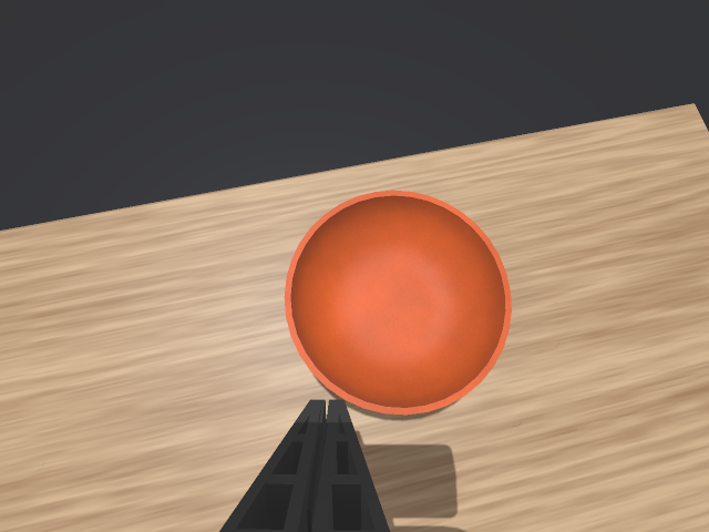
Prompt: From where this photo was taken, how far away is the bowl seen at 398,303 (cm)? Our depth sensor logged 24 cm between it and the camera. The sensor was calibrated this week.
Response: 24 cm

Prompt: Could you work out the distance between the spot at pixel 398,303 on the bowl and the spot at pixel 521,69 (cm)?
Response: 112.3 cm

